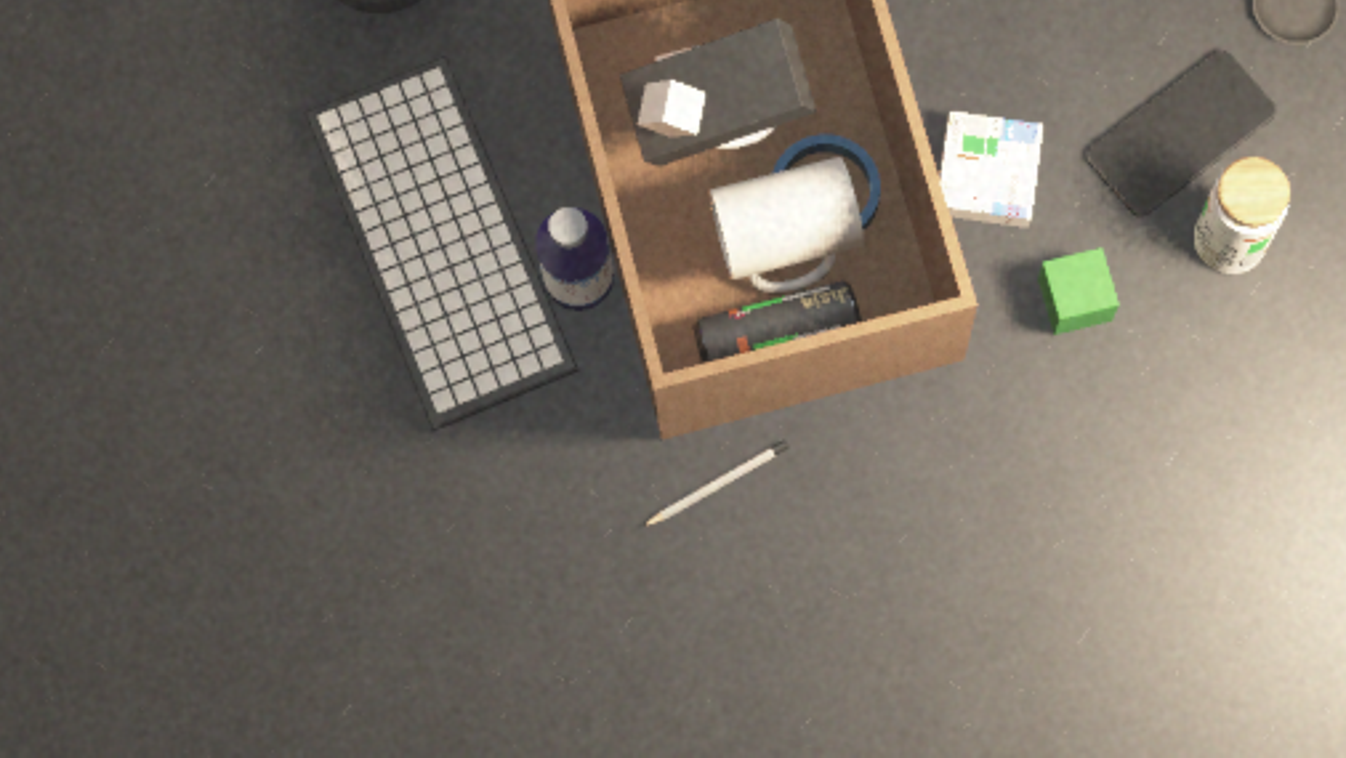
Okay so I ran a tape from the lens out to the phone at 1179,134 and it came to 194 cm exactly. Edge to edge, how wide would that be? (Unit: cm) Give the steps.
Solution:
Distance = 194.0 cm, as given
Edge pixels: (1155, 99), (1206, 166)
Size in pixels = √((1206 − 1155)² + (166 − 99)²) = 84 px
Focal length ≈ 2980 px
Physical size = distance × size in pixels / focal length = 194.0 × 84 / 2980 = 5.5 cm
